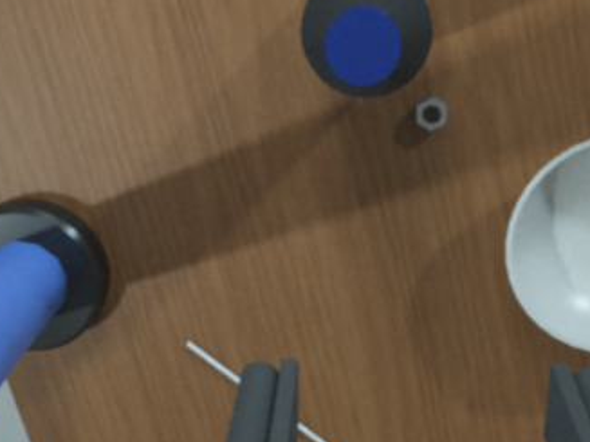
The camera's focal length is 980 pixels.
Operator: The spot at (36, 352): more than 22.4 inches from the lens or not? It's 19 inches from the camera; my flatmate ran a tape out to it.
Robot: nope
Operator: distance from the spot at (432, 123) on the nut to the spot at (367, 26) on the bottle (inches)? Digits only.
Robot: 5
